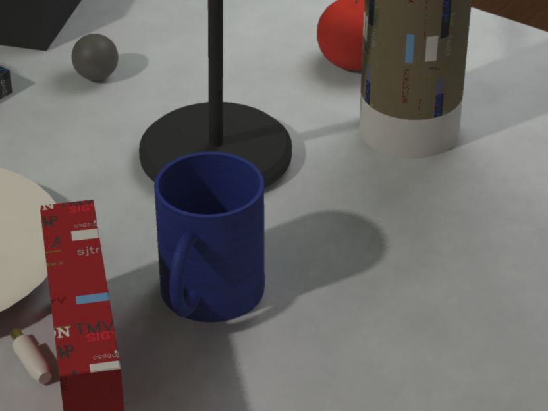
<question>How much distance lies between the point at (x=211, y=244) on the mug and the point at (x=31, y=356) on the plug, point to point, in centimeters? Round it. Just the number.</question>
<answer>15</answer>
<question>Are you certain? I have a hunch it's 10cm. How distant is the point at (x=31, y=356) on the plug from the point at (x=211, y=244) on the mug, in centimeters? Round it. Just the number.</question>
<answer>15</answer>
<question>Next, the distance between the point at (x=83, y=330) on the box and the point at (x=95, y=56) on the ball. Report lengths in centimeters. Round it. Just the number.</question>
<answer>44</answer>
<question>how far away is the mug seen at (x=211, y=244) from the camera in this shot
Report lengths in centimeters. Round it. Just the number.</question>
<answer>106</answer>
